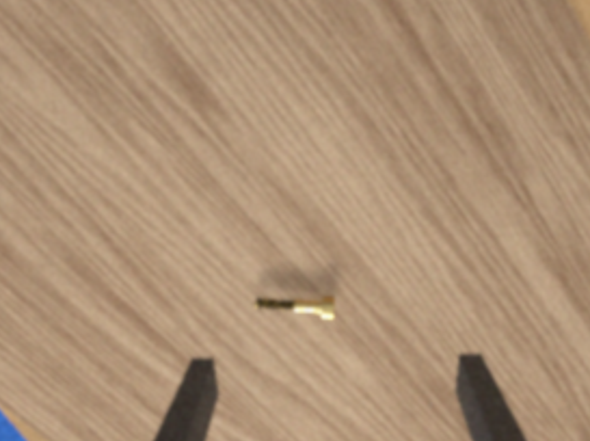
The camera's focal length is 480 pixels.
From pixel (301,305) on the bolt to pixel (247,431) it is 8 centimeters.
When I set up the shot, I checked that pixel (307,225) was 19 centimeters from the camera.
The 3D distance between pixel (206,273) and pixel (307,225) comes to 4.7 centimeters.
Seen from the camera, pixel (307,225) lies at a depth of 19 centimeters.
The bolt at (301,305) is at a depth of 19.6 centimeters.
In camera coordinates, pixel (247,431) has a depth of 23.3 centimeters.
